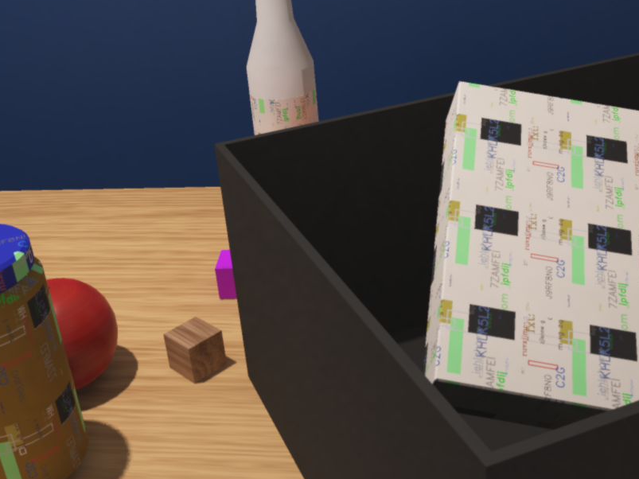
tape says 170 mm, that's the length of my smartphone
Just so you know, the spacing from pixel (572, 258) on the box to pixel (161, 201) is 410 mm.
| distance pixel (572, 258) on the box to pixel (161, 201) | 410 mm |
